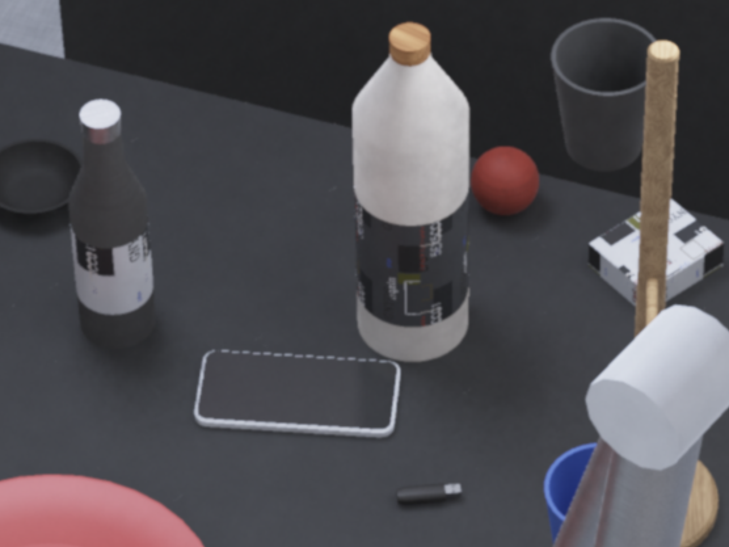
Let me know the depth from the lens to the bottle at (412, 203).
327 centimeters
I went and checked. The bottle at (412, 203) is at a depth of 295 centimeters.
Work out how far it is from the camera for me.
295 centimeters
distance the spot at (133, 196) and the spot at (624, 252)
37 centimeters
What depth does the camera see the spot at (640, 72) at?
289 centimeters
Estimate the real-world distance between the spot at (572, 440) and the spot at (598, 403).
64 centimeters
